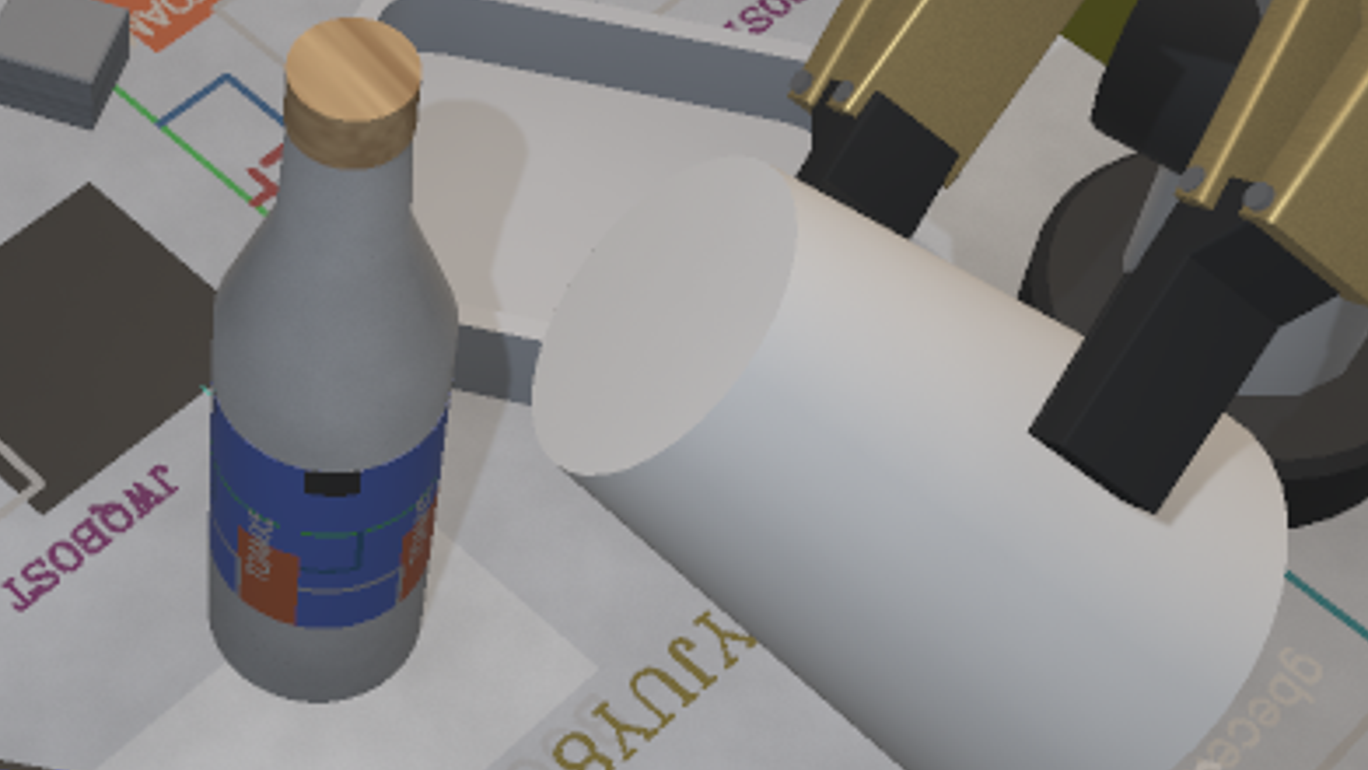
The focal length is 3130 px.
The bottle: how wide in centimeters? 5.7
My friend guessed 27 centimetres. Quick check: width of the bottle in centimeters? 5.7
